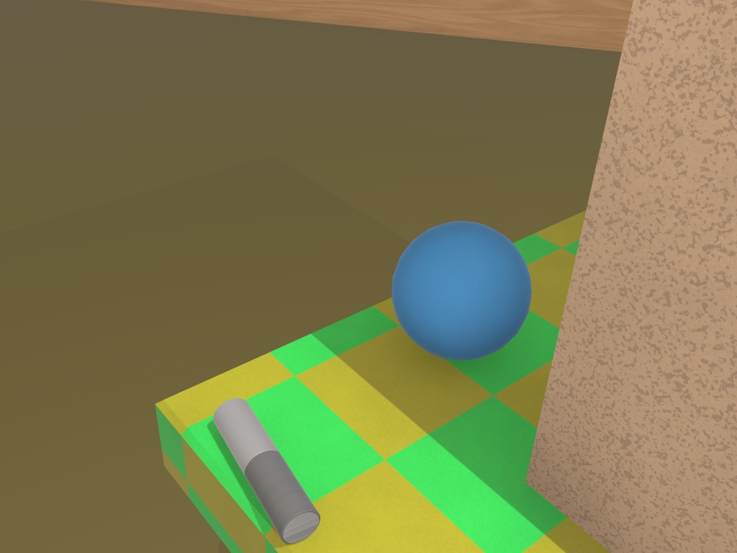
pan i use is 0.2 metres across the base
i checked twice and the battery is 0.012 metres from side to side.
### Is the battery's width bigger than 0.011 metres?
Yes

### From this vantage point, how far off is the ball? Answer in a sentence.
That's 0.258 metres.

